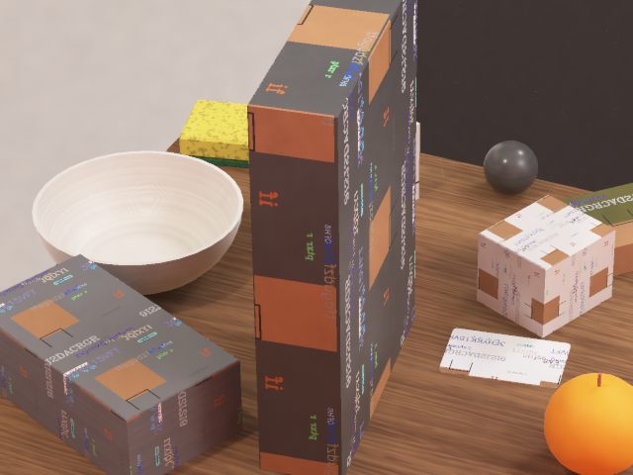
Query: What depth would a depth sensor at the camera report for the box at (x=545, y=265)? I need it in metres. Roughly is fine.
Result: about 1.8 m
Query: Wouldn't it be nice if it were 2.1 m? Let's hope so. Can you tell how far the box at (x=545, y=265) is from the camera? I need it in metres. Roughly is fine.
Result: about 1.8 m
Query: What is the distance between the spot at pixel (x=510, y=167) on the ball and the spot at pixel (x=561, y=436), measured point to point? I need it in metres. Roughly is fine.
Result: about 0.3 m
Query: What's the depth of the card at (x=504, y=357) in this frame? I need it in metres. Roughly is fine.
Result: about 1.8 m
